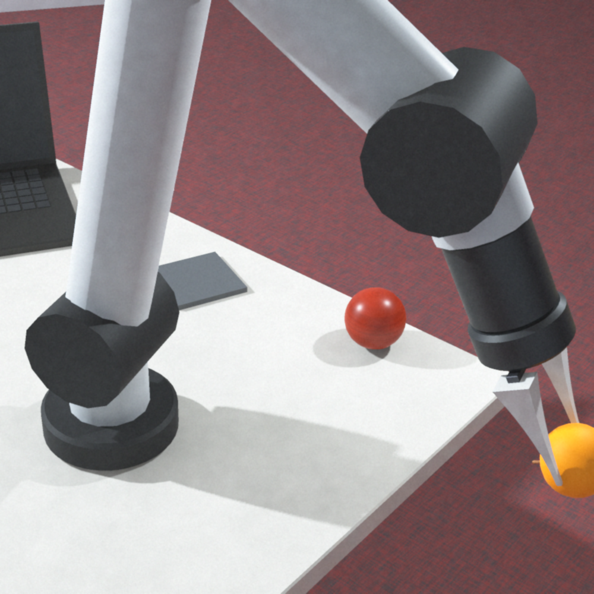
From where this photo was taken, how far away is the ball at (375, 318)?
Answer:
Approximately 119.5 centimetres
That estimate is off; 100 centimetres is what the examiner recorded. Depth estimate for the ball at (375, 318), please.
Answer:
100 centimetres
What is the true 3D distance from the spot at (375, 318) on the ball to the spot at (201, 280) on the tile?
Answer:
Approximately 20.6 centimetres
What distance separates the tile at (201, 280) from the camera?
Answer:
Approximately 111.5 centimetres
